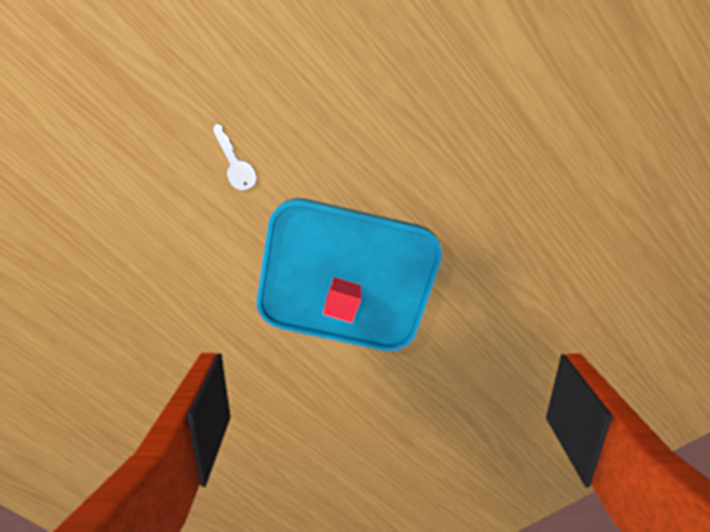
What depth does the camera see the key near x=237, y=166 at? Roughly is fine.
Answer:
That's 0.37 m.
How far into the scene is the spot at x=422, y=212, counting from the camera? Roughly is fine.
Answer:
It's 0.38 m away.
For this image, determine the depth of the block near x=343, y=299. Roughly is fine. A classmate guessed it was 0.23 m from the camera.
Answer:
Around 0.39 m.
